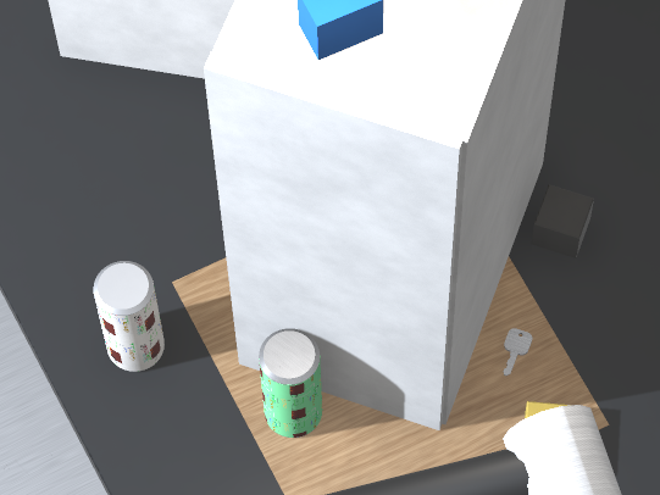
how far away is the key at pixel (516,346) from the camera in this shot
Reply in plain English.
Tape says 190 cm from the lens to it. The camera is 190 cm from the key at pixel (516,346).
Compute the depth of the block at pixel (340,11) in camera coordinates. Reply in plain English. That's 146 cm.
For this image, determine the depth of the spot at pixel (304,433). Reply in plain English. The camera is 187 cm from the spot at pixel (304,433).
